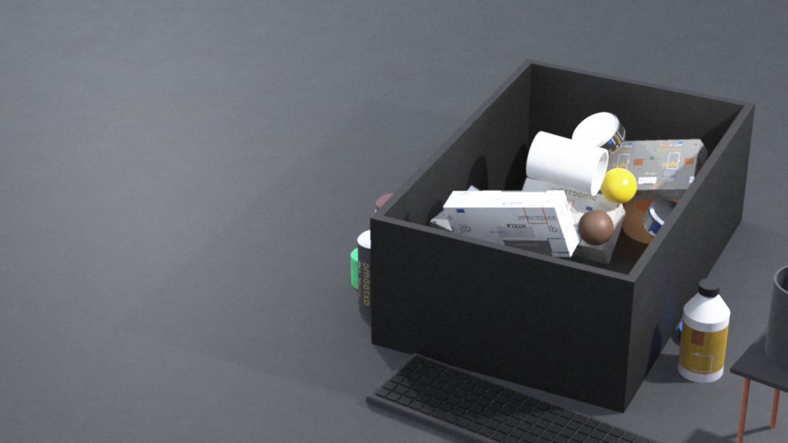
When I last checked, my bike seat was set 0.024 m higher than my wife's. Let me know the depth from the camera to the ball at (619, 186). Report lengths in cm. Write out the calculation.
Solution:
Physical size ≈ 5.3 cm
Edges: (602, 180), (634, 191)
Size in pixels = √((634 − 602)² + (191 − 180)²) = 34 px
Focal length ≈ 1690 px
Distance from the camera = focal length × physical size / size in pixels = 1690 × 5.3 / 34 = 263.4 cm
